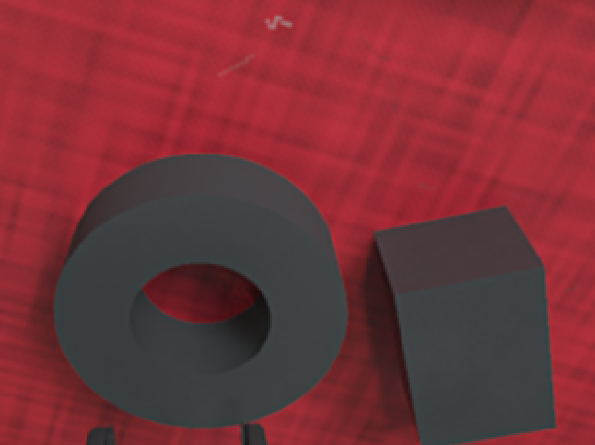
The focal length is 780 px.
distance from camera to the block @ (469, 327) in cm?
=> 17.8cm
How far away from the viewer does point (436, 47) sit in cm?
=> 16.9cm
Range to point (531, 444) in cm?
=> 23.5cm
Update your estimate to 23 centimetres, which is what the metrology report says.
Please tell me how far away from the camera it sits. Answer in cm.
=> 23cm
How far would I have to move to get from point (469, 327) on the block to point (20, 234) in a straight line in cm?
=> 10.3cm
